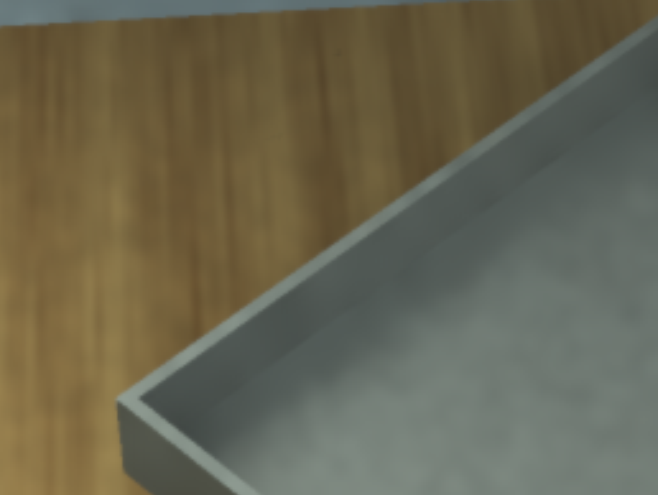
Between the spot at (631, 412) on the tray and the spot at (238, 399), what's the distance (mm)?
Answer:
approx. 55 mm
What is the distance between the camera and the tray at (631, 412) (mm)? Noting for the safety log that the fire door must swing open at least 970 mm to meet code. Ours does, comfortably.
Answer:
approx. 419 mm
